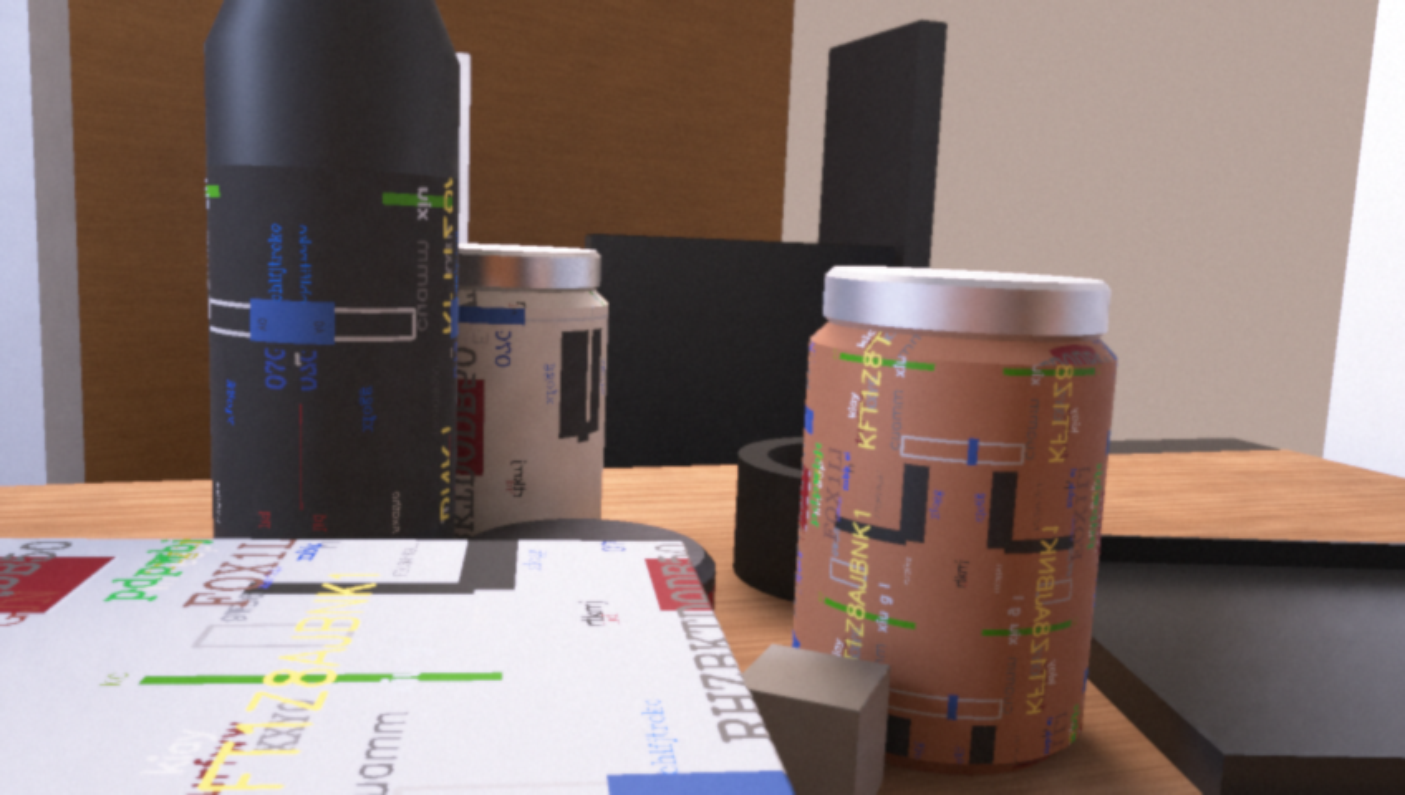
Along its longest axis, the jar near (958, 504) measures 127 mm.
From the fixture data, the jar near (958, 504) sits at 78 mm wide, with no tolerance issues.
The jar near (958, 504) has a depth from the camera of 280 mm.
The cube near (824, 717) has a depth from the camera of 260 mm.
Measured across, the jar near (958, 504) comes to 78 mm.
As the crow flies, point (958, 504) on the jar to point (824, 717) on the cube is 62 mm.
